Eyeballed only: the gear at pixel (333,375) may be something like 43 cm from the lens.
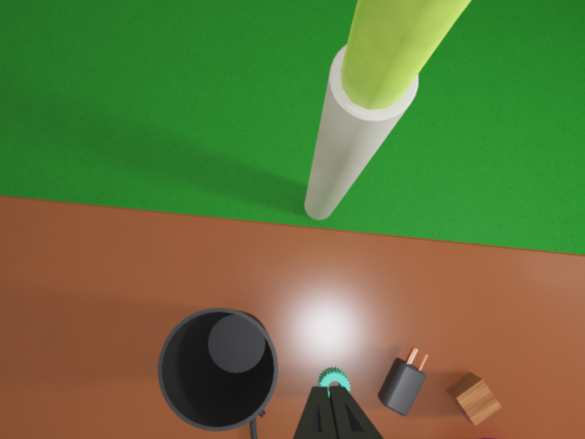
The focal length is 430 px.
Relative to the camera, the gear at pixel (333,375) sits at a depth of 40.2 cm.
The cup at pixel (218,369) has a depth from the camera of 41.6 cm.
